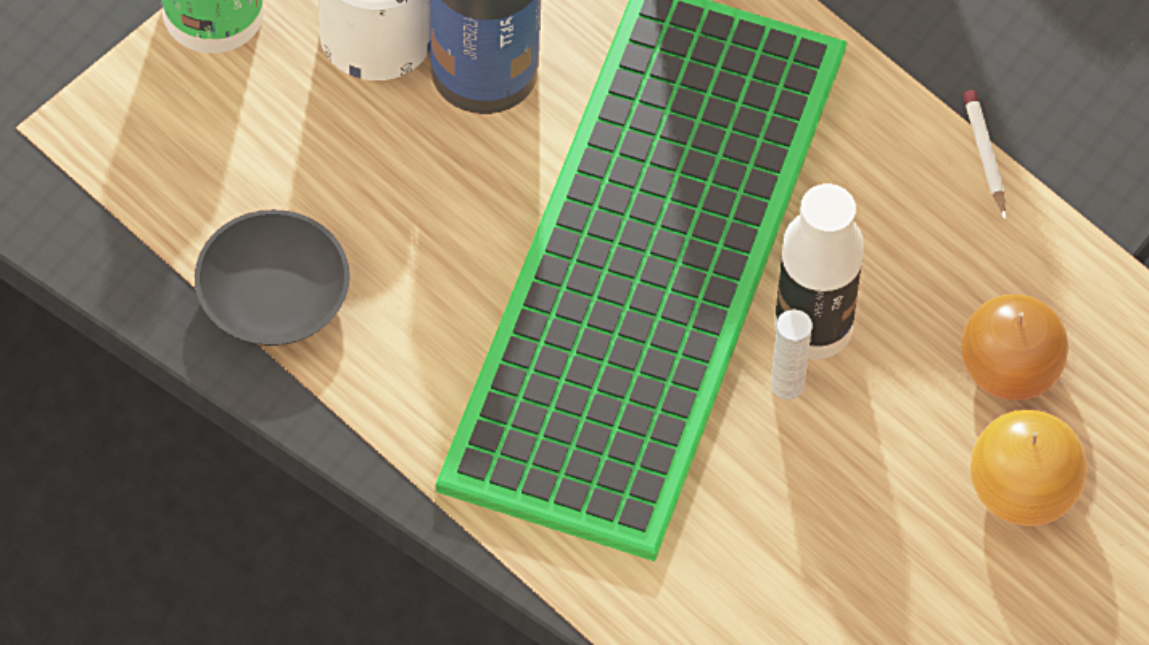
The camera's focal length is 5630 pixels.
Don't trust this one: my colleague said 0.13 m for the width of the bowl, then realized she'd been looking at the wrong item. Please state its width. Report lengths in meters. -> about 0.09 m
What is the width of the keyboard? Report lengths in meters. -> about 0.13 m
